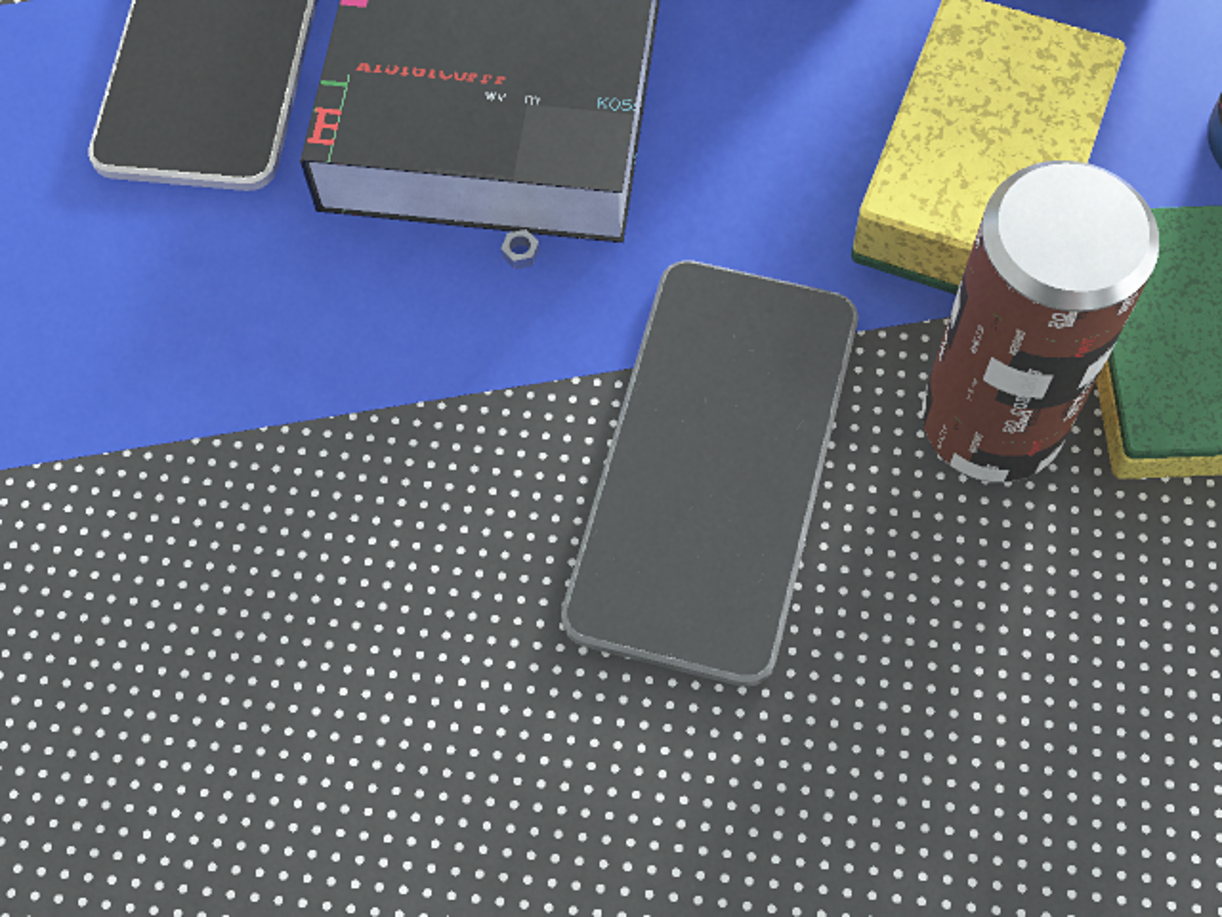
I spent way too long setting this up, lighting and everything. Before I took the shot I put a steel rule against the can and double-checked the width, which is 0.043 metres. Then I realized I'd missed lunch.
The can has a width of 0.043 metres.
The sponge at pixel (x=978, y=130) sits 0.538 metres from the camera.
